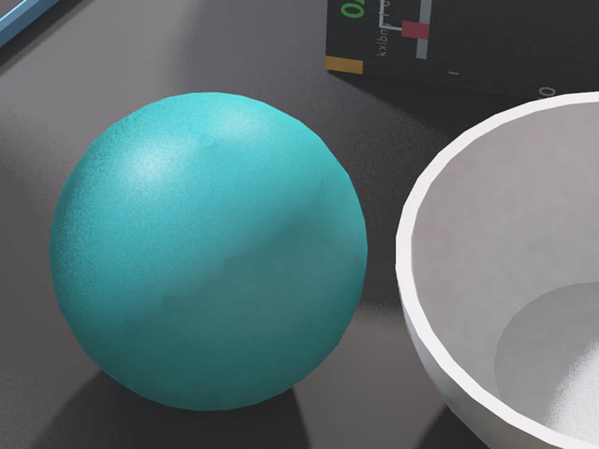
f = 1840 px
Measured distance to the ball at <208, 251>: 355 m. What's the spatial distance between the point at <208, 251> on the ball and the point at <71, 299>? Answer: They're about 34 mm apart.
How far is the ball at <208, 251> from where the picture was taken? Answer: That 355 m doesn't fit this picture. I'd estimate 355 mm.
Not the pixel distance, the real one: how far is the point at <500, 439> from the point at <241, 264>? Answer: The distance is about 60 mm.
